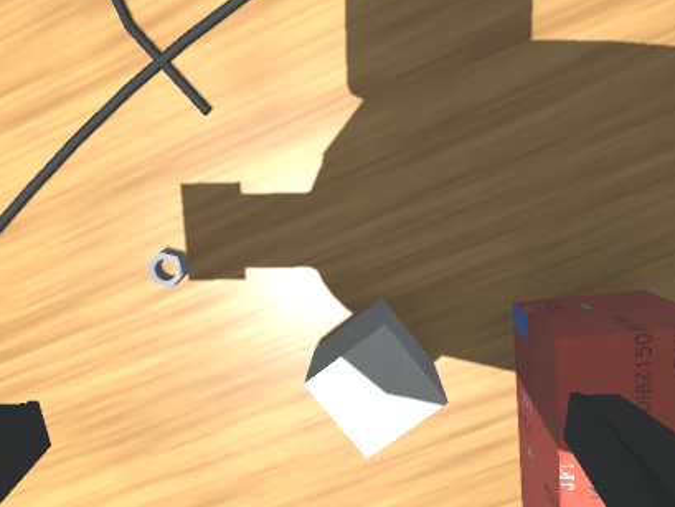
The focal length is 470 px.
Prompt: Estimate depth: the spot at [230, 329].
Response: 19.4 cm.

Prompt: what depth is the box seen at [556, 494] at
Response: 15.2 cm.

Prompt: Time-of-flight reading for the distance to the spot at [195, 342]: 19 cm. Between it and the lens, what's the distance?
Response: 19 cm.

